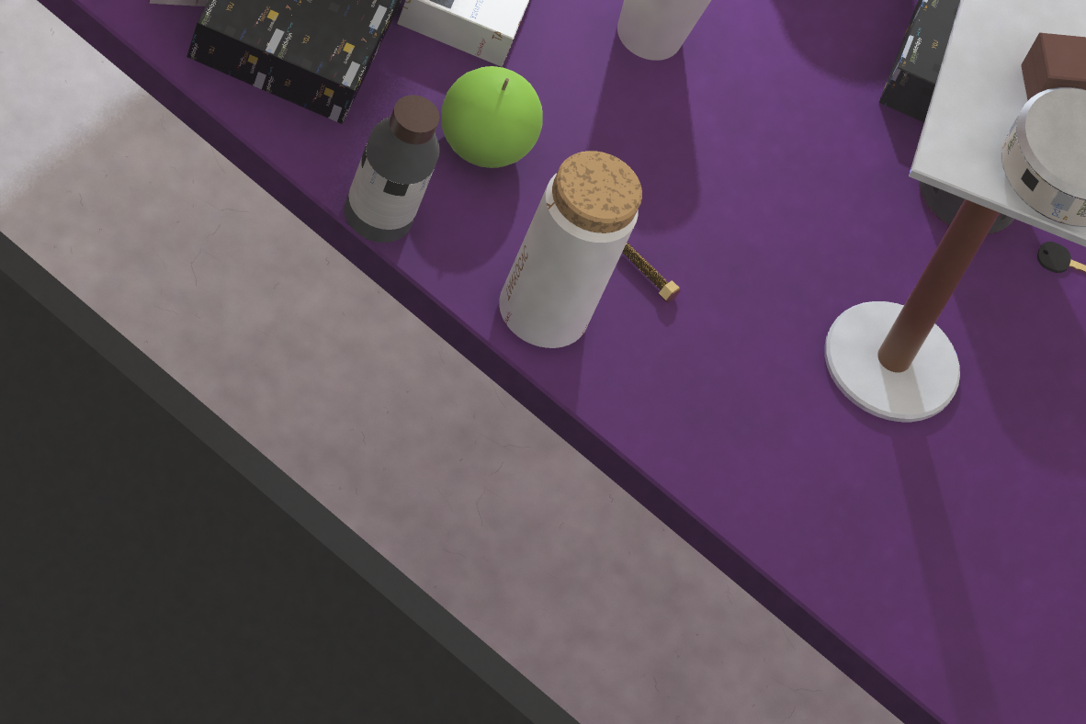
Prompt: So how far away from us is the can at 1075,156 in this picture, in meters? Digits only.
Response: 2.5

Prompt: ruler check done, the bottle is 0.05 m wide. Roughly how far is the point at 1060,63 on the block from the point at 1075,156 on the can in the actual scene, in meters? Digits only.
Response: 0.08

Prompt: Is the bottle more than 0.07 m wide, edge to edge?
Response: no

